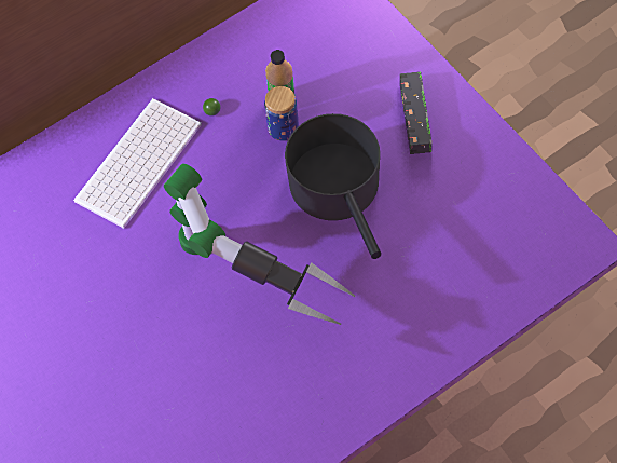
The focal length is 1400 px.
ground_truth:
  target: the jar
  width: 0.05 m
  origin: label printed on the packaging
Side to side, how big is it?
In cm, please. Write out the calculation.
Physical span = 5.0 cm (from the question)
No estimate is needed, so the answer is 5.0 cm.
